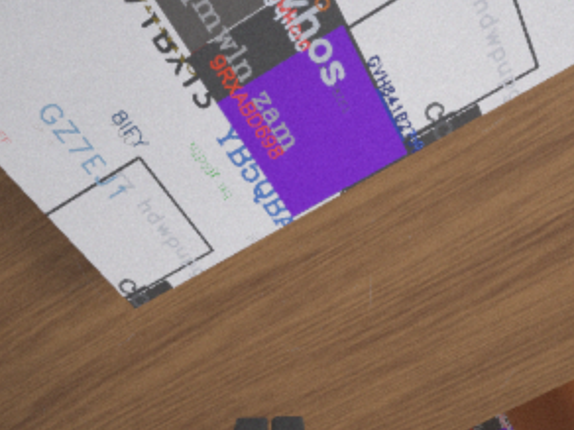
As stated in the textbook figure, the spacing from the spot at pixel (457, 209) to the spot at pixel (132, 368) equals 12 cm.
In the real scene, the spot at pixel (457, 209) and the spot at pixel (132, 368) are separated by 12 cm, point to point.
